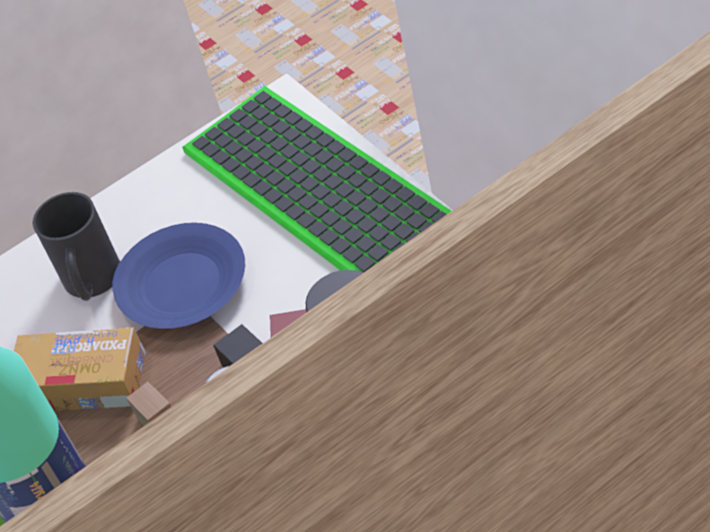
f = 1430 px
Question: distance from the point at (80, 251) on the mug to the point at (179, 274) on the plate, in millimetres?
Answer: approximately 111 mm

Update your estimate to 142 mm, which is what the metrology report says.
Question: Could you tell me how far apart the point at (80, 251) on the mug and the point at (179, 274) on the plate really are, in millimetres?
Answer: 142 mm

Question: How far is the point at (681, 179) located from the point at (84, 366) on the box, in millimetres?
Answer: approximately 927 mm

